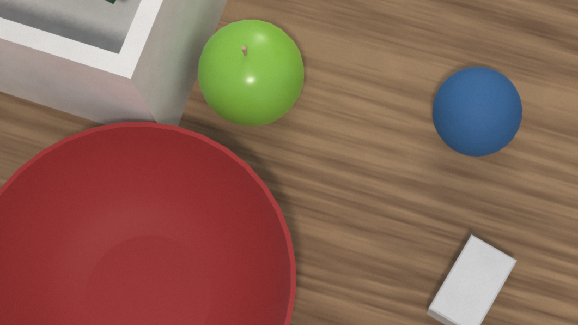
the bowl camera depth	67.1 centimeters
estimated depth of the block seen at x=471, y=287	64.4 centimeters
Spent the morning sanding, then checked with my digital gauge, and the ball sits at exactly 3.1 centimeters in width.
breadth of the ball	3.1 centimeters
